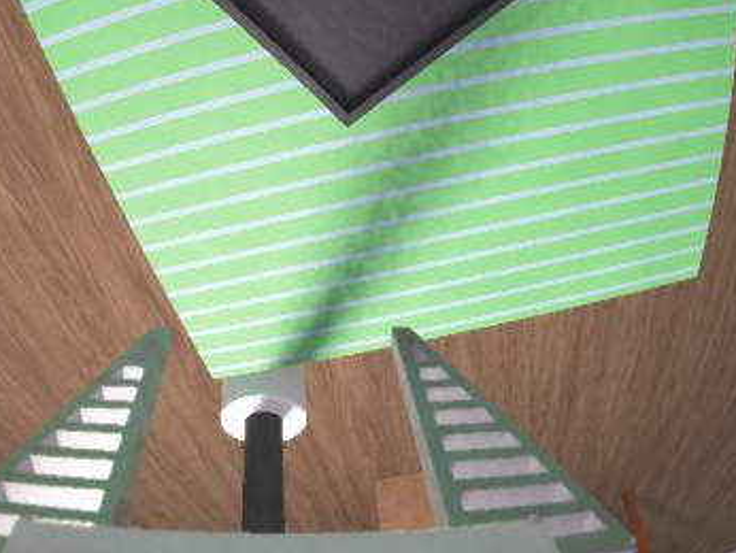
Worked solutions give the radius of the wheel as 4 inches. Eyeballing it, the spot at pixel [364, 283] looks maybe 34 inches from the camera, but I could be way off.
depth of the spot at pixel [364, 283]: 21.6 inches
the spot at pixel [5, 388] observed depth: 67.6 inches
